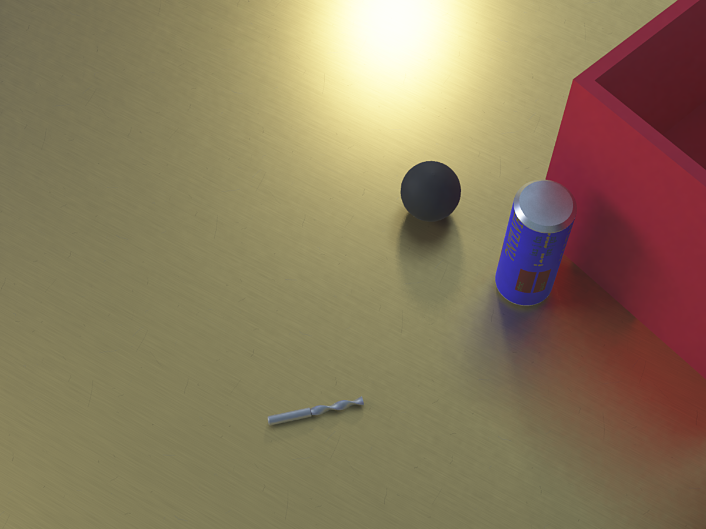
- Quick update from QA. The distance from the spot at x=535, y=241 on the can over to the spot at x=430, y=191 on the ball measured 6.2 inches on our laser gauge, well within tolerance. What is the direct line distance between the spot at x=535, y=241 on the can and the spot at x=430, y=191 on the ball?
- Taking depth into account, the spot at x=535, y=241 on the can and the spot at x=430, y=191 on the ball are 6.2 inches apart.
